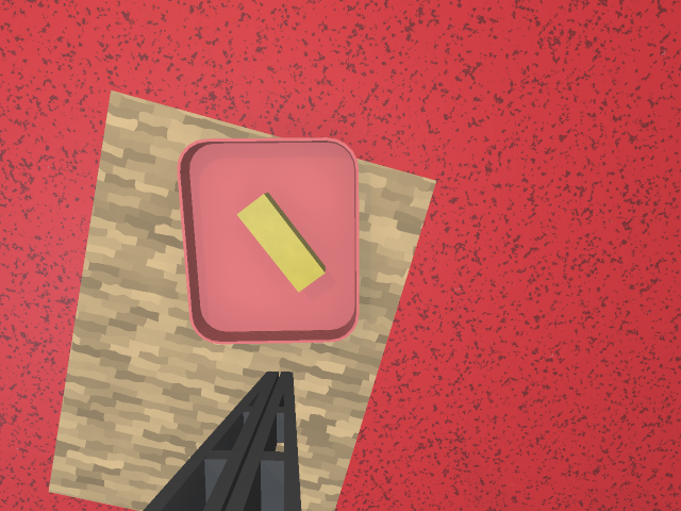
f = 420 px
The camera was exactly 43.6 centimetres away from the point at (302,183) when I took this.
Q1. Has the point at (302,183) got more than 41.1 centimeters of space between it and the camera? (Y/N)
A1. Y

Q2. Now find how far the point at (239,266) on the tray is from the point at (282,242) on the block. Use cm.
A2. 6.5

